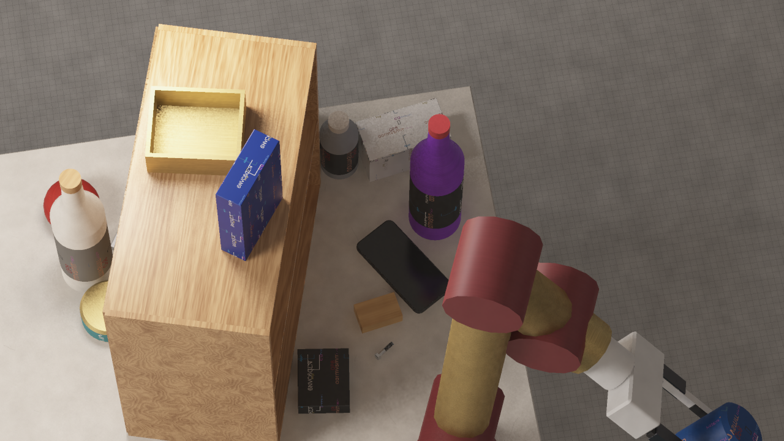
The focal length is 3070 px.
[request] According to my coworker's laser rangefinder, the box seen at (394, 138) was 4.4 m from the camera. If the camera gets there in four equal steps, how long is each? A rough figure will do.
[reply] 1.1 m.
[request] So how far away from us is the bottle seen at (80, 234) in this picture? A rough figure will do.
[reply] Around 4.2 m.
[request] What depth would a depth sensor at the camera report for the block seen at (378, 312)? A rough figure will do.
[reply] Around 4.3 m.
